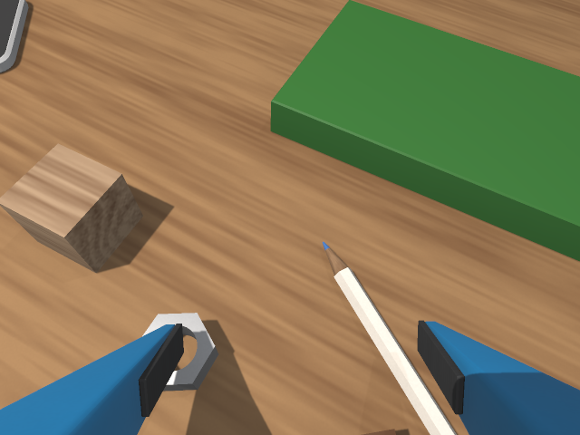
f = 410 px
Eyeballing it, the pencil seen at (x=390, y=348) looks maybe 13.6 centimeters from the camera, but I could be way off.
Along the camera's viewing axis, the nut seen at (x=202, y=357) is 15.1 centimeters out.
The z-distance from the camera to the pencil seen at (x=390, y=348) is 16.1 centimeters.
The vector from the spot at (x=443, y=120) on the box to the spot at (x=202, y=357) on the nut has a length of 15.5 centimeters.
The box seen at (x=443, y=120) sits 20.4 centimeters from the camera.
